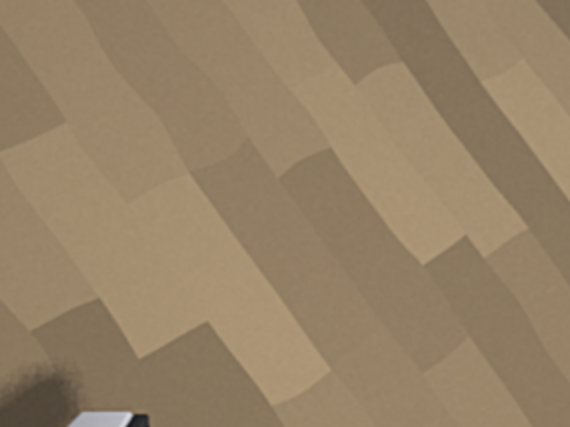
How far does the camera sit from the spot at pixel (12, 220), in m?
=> 0.43 metres
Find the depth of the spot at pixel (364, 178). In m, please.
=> 0.473 metres
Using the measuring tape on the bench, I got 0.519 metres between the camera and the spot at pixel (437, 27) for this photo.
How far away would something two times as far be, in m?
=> 1.038 metres
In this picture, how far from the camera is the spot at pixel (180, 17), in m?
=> 0.486 metres
